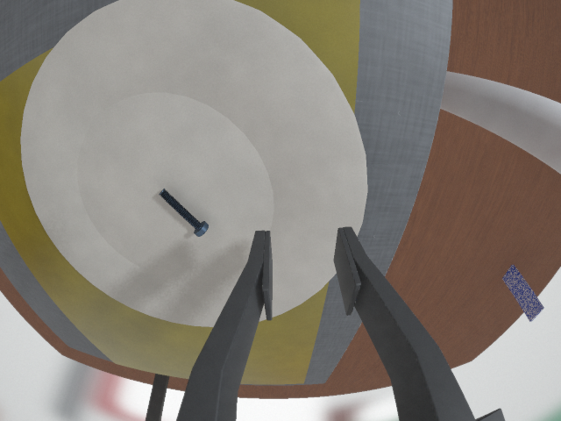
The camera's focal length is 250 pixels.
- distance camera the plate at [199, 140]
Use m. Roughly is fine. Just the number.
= 0.13
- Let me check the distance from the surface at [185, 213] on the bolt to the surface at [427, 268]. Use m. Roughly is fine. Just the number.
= 1.88
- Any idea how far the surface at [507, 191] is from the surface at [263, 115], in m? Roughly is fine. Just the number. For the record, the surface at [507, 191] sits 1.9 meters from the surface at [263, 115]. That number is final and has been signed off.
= 1.9
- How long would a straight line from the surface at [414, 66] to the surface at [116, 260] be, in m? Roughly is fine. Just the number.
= 0.27
